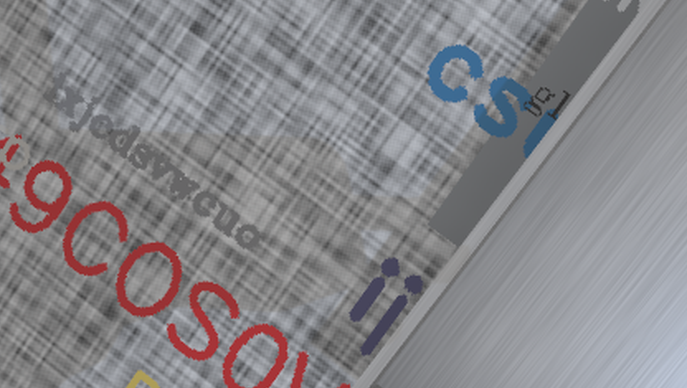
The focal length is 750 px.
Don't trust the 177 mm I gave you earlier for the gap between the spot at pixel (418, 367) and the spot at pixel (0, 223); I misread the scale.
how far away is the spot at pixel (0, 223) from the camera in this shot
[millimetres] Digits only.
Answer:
285
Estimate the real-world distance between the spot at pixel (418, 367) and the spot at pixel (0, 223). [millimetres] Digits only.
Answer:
156
